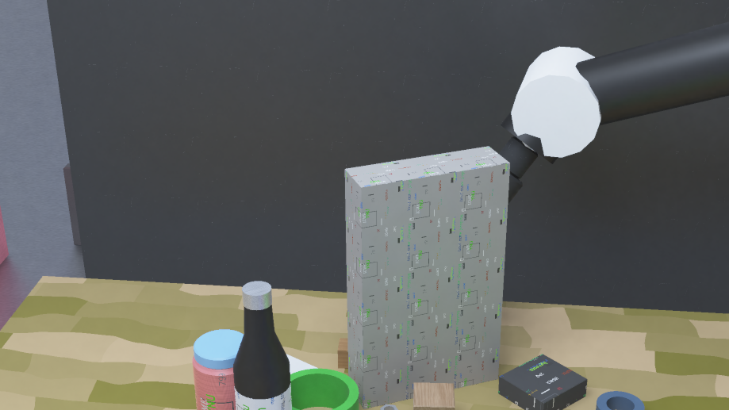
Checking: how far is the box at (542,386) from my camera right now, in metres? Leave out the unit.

1.29

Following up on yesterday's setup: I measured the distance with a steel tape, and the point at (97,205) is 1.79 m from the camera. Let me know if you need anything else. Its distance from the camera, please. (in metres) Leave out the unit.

1.79

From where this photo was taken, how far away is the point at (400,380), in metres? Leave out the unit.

1.33

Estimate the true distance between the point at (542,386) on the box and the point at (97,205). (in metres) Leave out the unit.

0.84

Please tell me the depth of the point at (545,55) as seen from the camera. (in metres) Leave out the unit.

1.45

